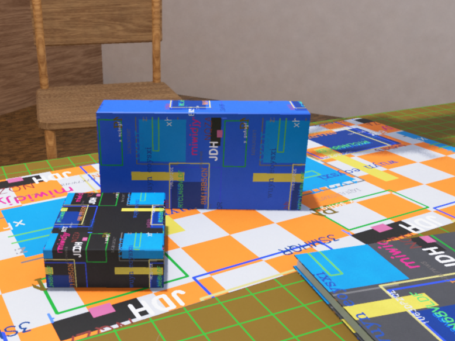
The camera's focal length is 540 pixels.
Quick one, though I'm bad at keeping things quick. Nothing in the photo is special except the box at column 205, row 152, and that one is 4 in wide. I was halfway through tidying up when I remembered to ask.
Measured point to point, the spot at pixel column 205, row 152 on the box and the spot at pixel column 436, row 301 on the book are 9 in apart.
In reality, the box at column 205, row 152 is 4 in wide.
